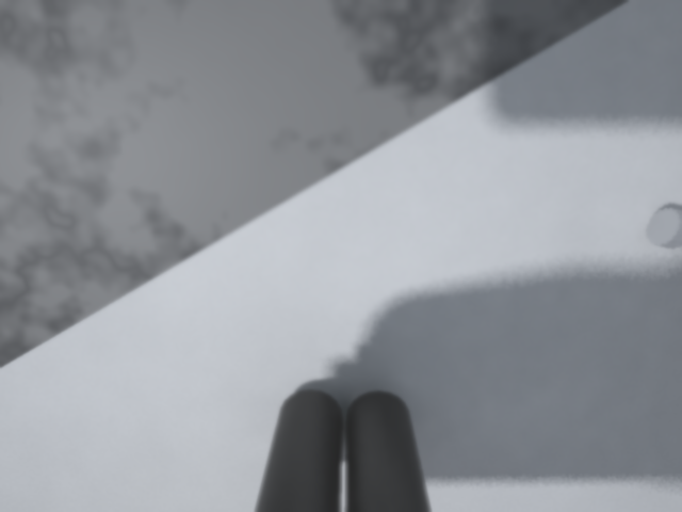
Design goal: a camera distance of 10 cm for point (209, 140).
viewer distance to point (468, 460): 10 cm
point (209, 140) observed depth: 7.5 cm
